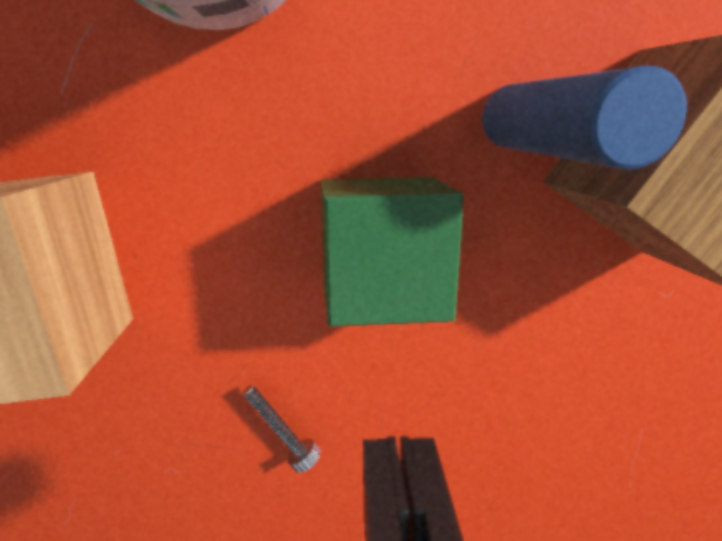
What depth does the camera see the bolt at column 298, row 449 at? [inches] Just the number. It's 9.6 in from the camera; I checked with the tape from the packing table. 9.6
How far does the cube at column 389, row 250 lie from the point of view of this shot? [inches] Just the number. 7.1
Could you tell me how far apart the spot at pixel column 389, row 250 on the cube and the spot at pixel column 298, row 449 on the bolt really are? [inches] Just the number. 4.8
